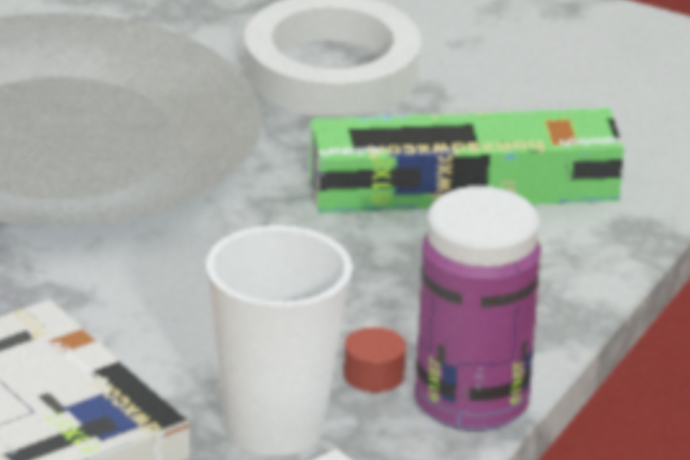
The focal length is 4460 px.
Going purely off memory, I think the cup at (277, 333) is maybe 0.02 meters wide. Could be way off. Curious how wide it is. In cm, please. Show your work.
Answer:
Distance from the camera ~ 239.1 cm
Edge pixels: (215, 341), (338, 341)
Size in pixels = 338 - 215 = 123 px
Actual size = distance from the camera * size in pixels / focal length = 239.1 * 123 / 4460 = 6.6 cm
